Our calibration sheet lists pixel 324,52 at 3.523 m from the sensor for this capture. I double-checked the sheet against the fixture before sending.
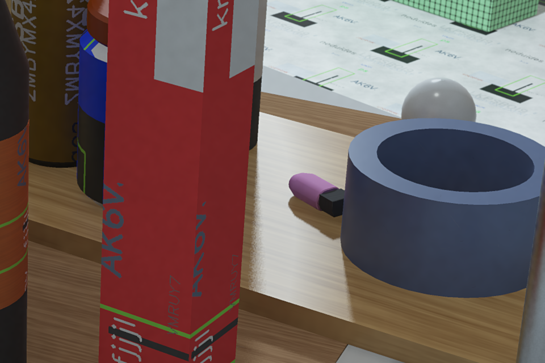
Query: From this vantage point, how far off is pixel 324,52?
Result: 3.523 m
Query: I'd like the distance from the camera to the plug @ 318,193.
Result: 0.937 m
